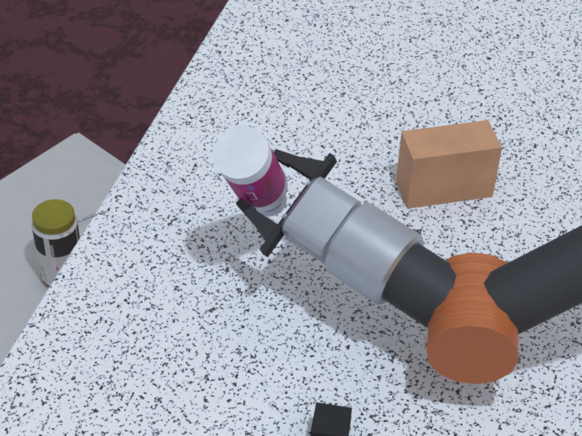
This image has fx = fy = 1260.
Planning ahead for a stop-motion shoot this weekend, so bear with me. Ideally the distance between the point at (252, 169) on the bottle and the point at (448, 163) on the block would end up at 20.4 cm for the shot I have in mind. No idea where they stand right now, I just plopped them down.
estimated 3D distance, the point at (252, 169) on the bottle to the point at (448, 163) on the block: 24 cm
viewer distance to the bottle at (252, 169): 101.8 cm
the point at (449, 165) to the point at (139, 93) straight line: 169.9 cm
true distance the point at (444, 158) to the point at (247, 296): 22.6 cm
